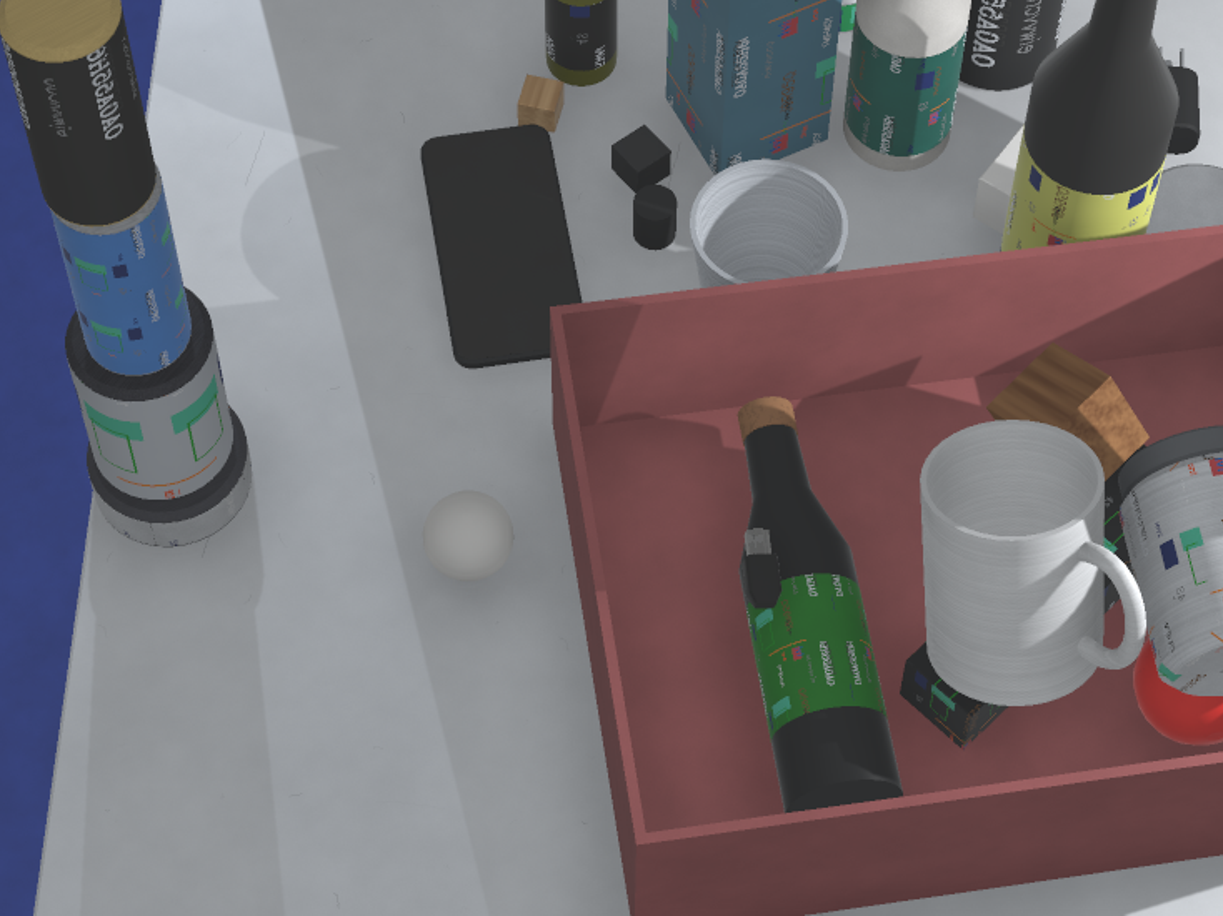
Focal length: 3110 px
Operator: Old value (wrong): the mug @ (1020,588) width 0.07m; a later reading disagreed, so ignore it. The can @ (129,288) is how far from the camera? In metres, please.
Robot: Approx. 1.48m
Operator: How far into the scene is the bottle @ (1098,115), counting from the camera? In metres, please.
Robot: Approx. 1.57m
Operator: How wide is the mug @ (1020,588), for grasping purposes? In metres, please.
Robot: Approx. 0.1m
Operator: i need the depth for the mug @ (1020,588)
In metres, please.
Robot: Approx. 1.49m
